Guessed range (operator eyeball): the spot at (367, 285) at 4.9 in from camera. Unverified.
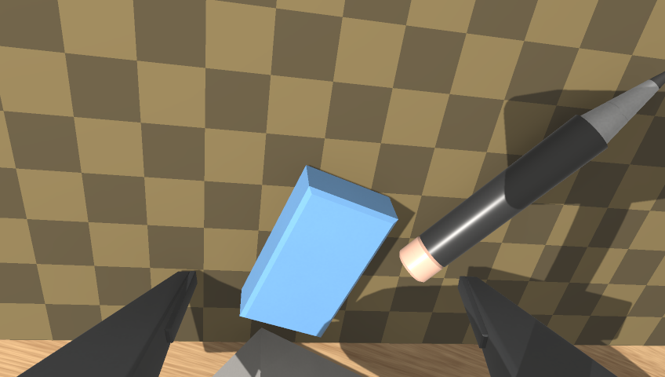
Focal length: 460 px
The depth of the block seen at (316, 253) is 5.5 in.
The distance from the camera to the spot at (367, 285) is 6.7 in.
